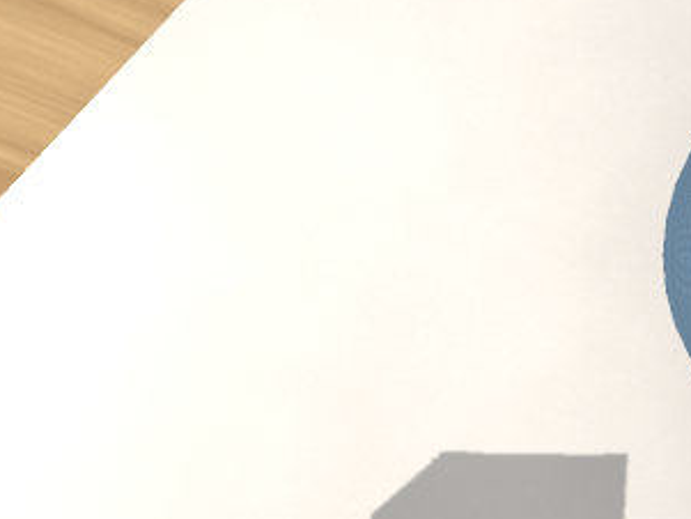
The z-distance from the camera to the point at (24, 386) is 5.6 inches.
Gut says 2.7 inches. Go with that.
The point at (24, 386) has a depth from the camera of 5.6 inches.
